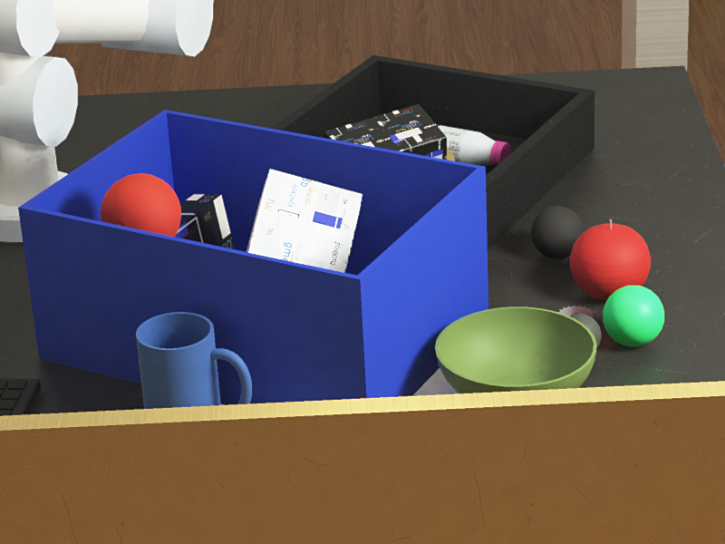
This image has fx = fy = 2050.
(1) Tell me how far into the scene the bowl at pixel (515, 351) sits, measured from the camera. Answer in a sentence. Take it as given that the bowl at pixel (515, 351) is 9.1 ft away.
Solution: The bowl at pixel (515, 351) has a depth from the camera of 9.1 ft.
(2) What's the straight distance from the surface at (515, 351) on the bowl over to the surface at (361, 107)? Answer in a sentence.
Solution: A string stretched from the surface at (515, 351) on the bowl to the surface at (361, 107) would measure 2.8 ft.
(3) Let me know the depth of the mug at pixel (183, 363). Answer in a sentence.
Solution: Along the camera's viewing axis, the mug at pixel (183, 363) is 8.5 ft out.
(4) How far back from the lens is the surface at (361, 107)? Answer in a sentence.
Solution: In camera coordinates, the surface at (361, 107) has a depth of 11.5 ft.
